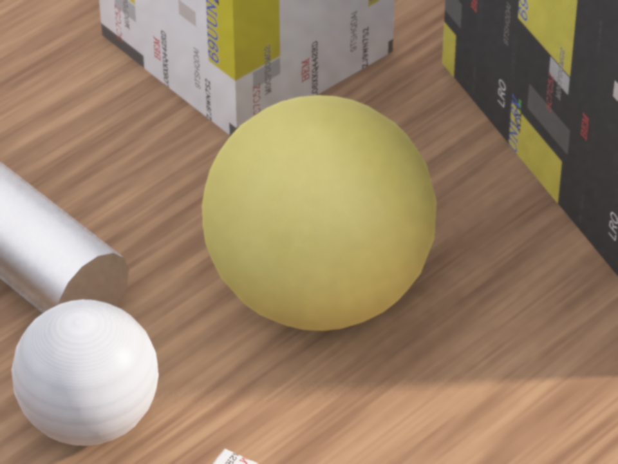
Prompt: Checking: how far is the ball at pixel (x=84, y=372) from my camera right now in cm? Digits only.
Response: 63.4

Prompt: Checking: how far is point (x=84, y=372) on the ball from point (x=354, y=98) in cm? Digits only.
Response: 17.2

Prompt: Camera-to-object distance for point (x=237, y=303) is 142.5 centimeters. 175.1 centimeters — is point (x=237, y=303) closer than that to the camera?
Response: Yep

